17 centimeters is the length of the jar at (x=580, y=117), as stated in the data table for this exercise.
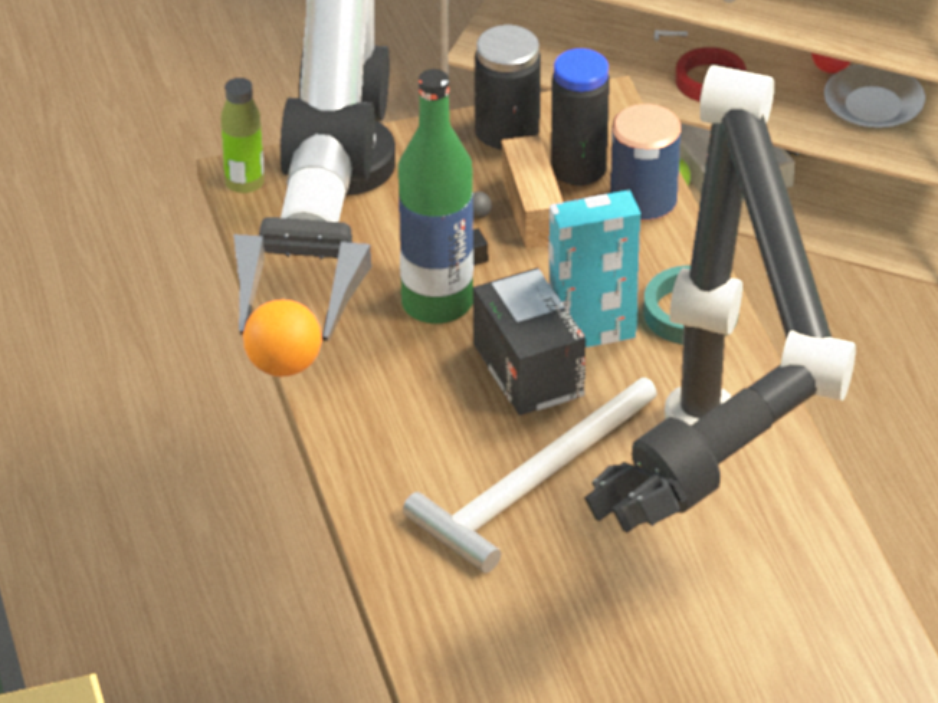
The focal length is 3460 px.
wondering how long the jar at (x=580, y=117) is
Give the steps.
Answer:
True size = 17.0 cm (as stated)
There's nothing to calculate: the length is 17.0 cm.
